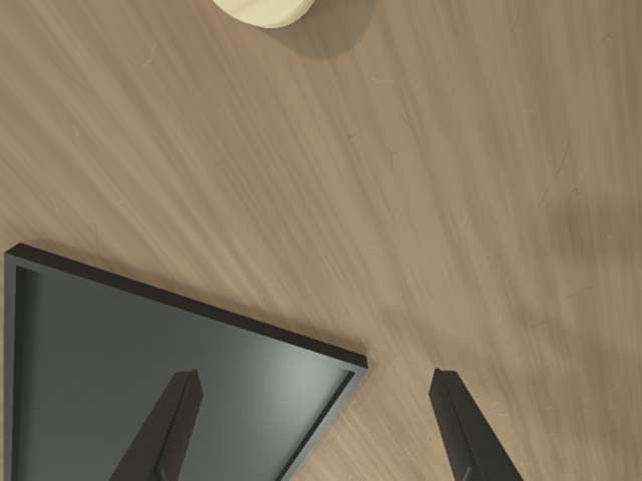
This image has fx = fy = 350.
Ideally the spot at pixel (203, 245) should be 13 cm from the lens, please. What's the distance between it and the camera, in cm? 18.1 centimeters
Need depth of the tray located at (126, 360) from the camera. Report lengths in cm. 21.7 centimeters
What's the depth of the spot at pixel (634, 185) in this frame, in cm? 16.4 centimeters
